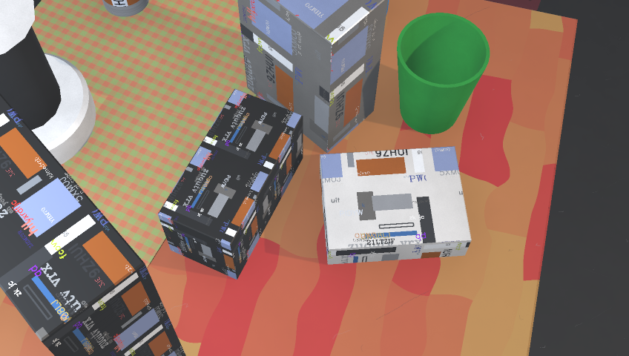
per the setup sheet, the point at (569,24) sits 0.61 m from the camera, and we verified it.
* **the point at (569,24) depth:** 0.61 m
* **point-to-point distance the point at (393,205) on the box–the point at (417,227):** 0.02 m
